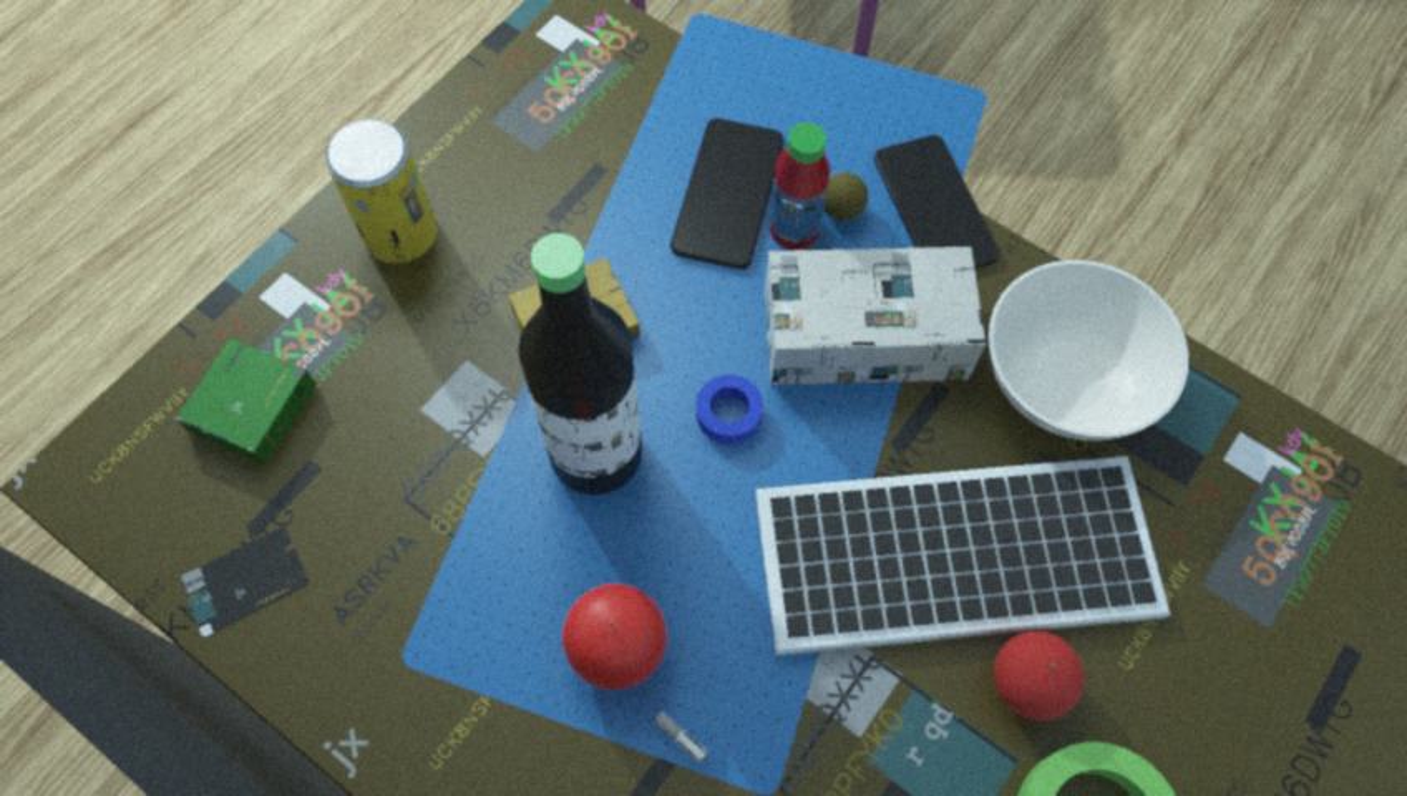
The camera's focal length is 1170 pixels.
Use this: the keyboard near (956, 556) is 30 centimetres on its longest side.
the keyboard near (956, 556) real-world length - 30 centimetres
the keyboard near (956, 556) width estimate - 12.9 centimetres
